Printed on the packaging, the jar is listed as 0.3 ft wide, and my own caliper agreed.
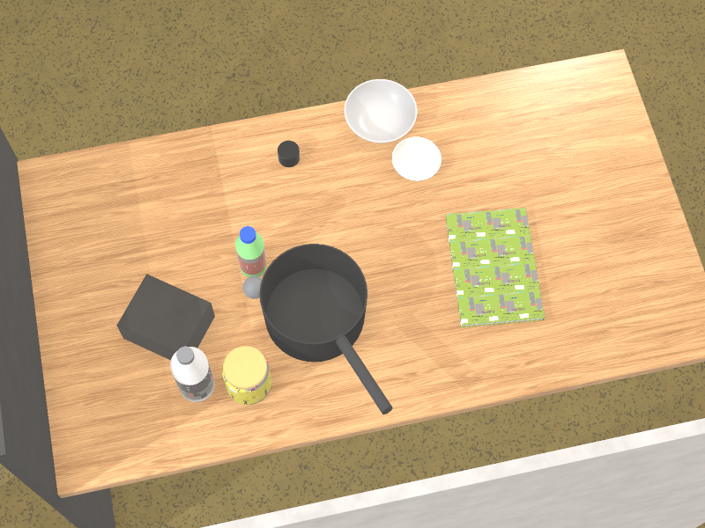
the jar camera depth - 7.6 ft
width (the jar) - 0.3 ft
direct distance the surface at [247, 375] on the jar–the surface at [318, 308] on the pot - 0.9 ft
